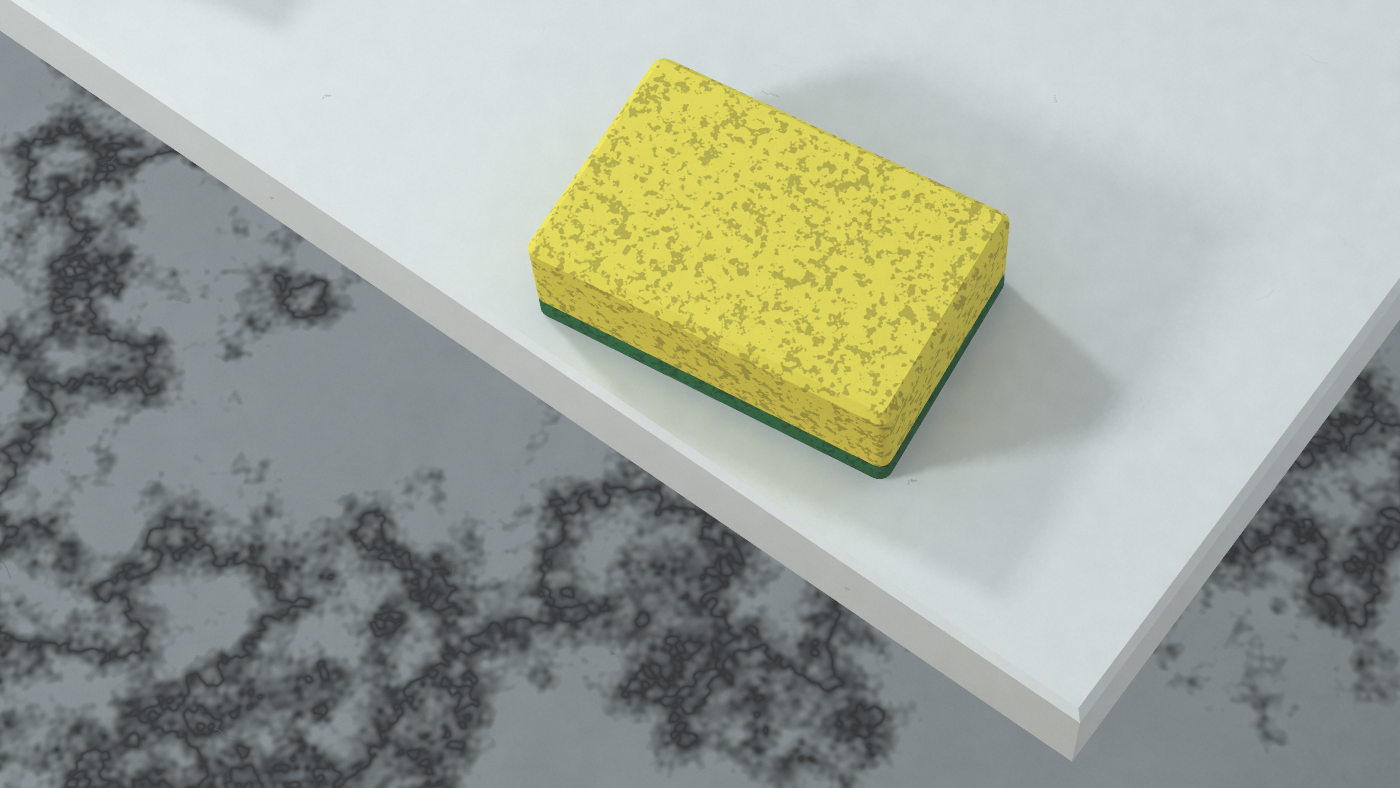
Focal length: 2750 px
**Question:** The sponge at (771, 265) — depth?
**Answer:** 63.9 cm

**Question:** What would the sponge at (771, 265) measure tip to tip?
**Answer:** 10.1 cm

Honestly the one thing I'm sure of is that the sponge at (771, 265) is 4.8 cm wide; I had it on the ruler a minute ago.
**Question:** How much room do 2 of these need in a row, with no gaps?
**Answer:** 9.6 cm

